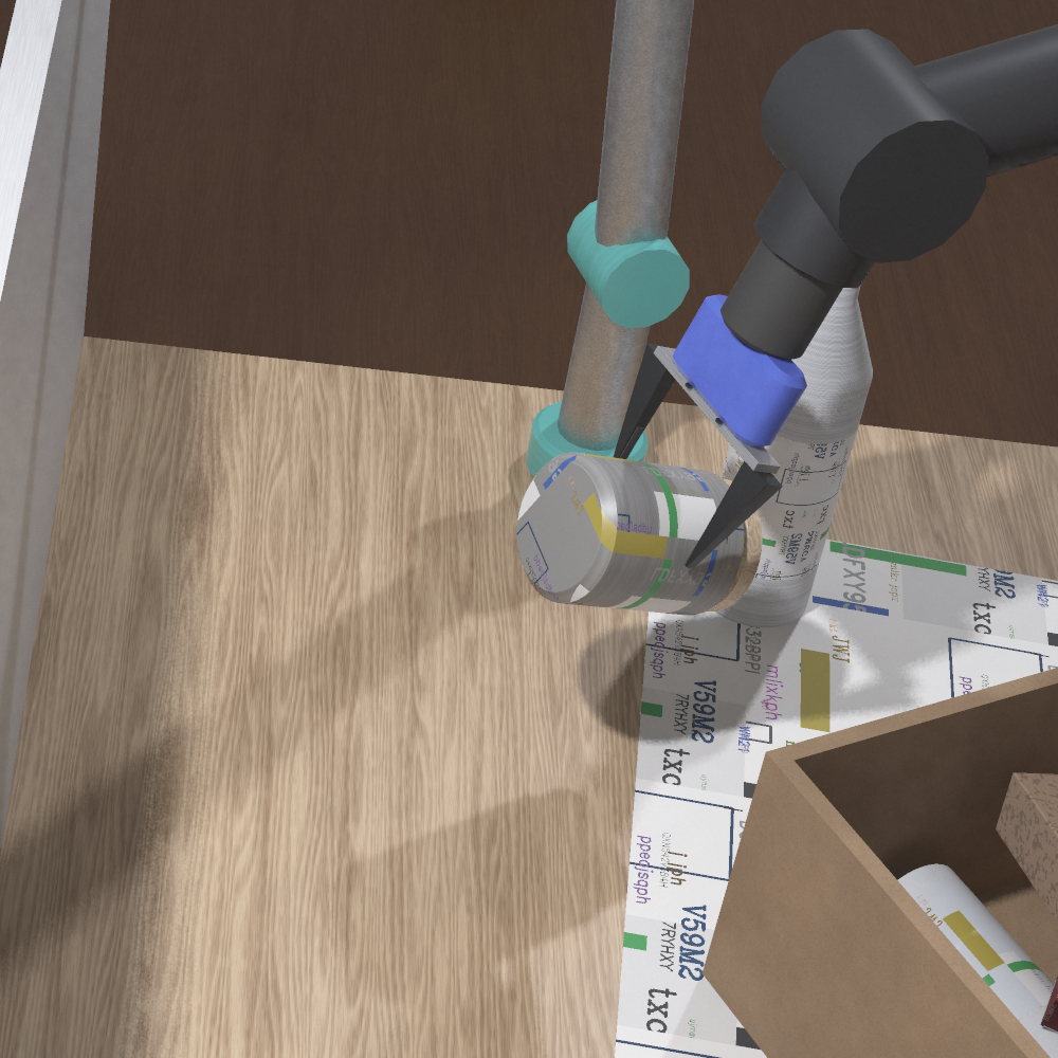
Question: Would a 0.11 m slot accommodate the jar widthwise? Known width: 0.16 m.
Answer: No

